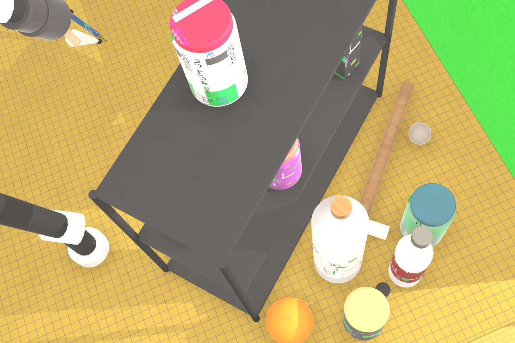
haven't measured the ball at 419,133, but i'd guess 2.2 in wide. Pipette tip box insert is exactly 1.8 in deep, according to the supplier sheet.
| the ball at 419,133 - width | 1.6 in |
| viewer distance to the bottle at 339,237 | 37.8 in |
